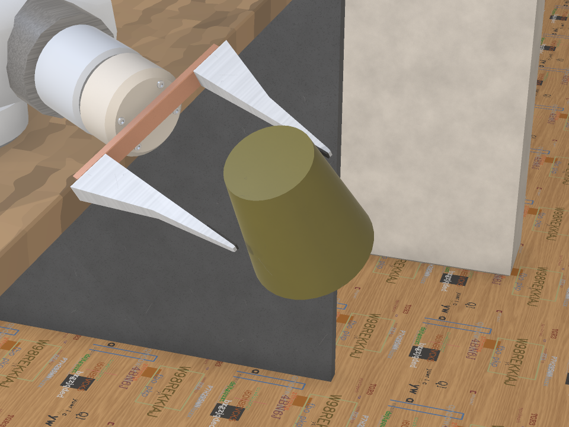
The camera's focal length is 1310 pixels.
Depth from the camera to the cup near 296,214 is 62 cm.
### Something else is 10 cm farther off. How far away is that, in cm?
72 cm

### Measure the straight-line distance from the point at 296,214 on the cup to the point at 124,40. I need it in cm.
roughly 49.5 cm

